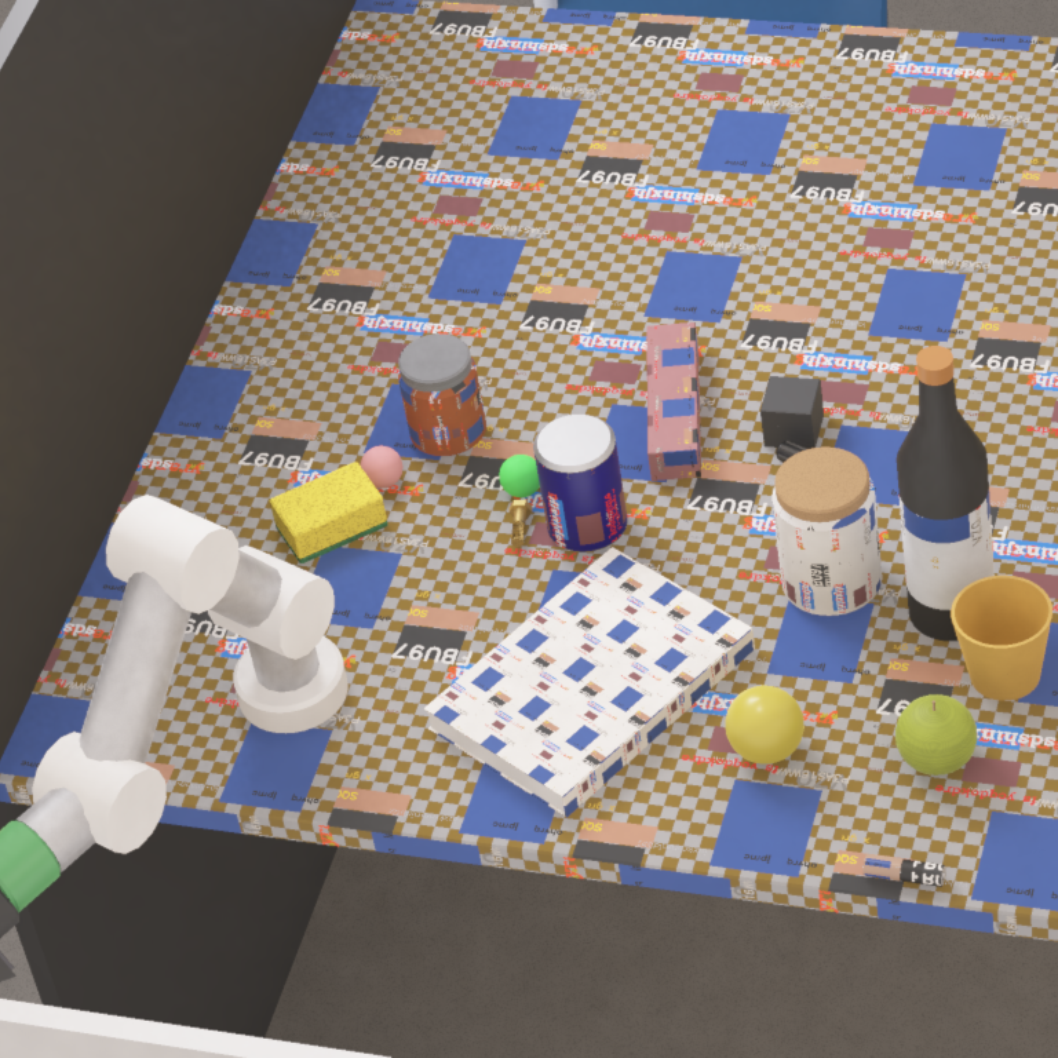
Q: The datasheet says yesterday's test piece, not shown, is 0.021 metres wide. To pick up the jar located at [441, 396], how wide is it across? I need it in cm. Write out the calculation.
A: Distance ≈ 352.2 cm
Endpoints: (404, 402), (478, 387)
Size in pixels = √((478 − 404)² + (402 − 387)²) = 76 px
Focal length ≈ 3800 px
Physical size = distance × size in pixels ÷ focal length = 352.2 × 76 ÷ 3800 = 7.0 cm
